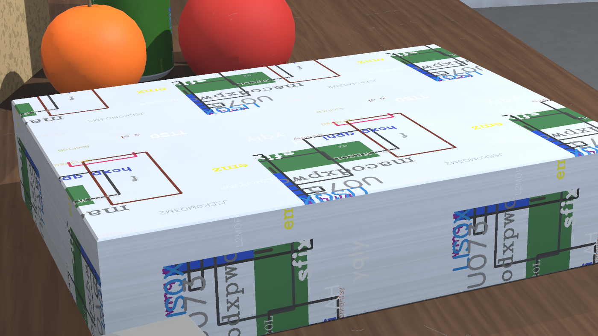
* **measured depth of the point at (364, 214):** 467 millimetres
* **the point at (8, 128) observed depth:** 718 millimetres
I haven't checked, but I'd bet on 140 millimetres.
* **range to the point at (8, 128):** 718 millimetres
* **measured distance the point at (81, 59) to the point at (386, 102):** 236 millimetres
